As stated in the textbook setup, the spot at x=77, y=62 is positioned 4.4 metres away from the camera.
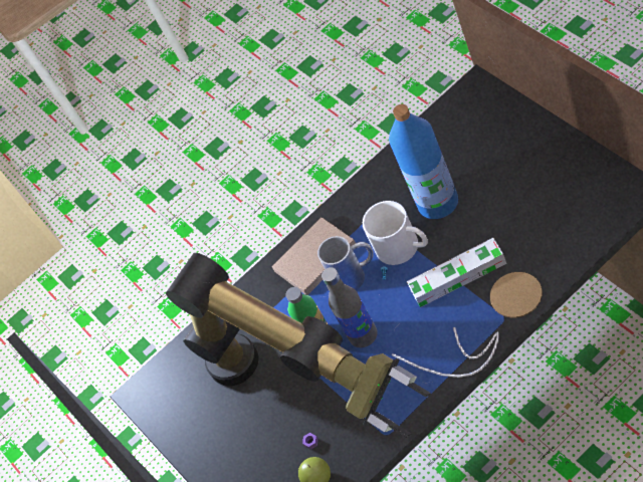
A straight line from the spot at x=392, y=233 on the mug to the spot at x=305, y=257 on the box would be 0.19 metres long.
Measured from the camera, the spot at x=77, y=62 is 4.4 metres away.
